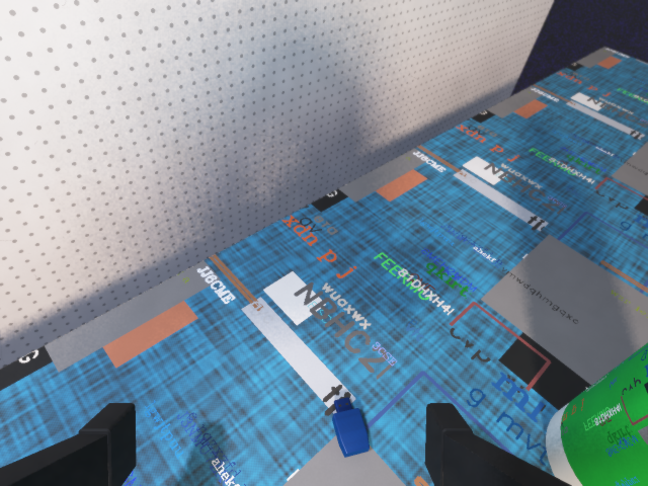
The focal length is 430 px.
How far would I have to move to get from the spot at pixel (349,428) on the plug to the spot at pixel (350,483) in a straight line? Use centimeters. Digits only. 2.3
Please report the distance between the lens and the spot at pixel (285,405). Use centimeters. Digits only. 21.4
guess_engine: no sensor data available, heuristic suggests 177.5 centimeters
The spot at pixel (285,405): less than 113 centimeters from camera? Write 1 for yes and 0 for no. 1
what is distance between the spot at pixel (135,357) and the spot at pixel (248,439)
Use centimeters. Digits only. 7.4
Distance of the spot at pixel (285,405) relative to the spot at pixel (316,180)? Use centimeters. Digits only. 31.2
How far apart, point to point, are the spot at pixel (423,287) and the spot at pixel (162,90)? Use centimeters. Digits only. 21.9
